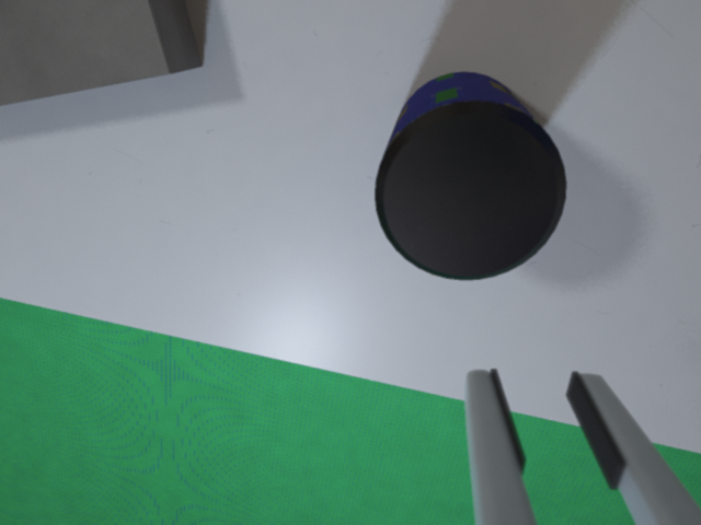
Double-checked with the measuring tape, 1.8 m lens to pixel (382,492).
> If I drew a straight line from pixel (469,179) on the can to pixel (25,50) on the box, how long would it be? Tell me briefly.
0.325 m
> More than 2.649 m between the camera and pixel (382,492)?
no
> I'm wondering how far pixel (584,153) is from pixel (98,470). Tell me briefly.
I get 2.106 m.
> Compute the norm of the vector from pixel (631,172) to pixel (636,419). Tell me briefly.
Straight line: 0.24 m.
